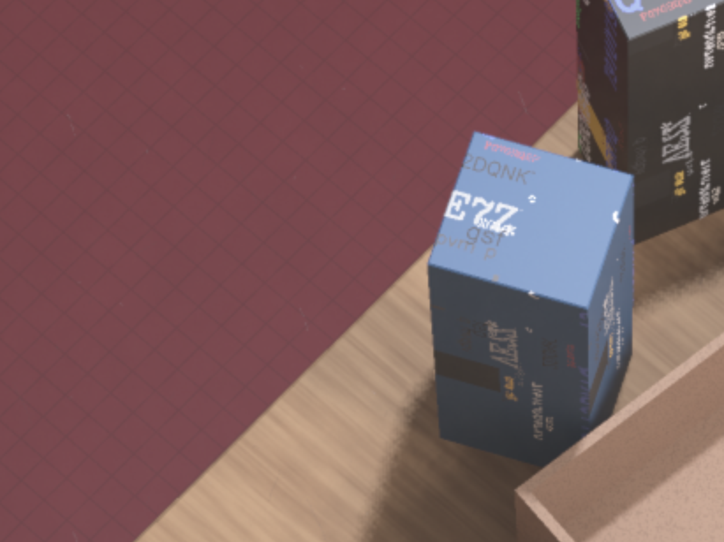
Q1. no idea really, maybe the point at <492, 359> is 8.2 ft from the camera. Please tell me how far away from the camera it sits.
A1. It's roughly 8.4 ft from the lens.

